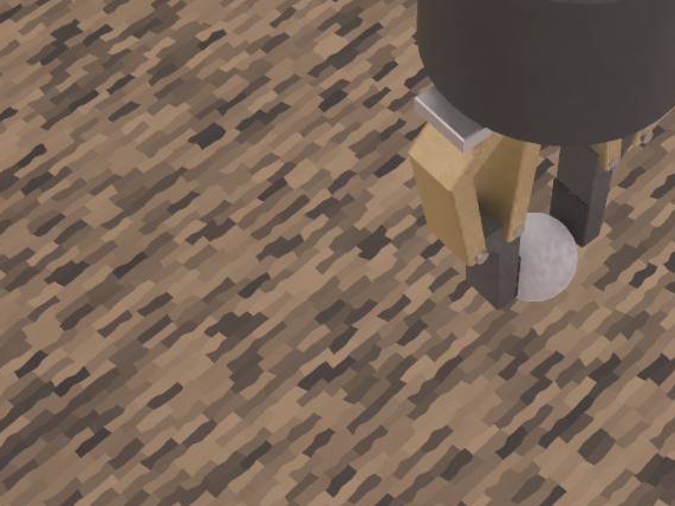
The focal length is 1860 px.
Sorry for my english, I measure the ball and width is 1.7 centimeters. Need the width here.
1.7 centimeters
